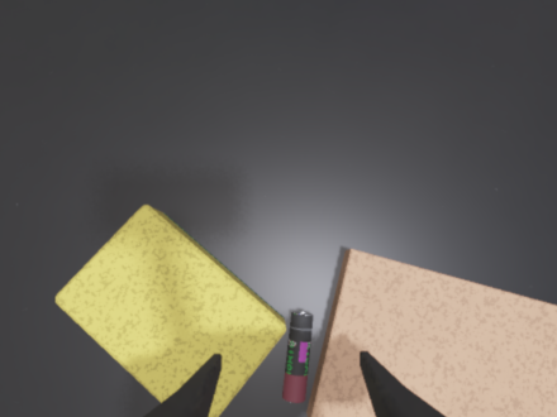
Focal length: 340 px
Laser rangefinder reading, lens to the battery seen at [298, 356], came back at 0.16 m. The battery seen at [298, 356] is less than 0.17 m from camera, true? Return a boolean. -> True
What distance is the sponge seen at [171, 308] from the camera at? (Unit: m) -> Roughly 0.15 m.
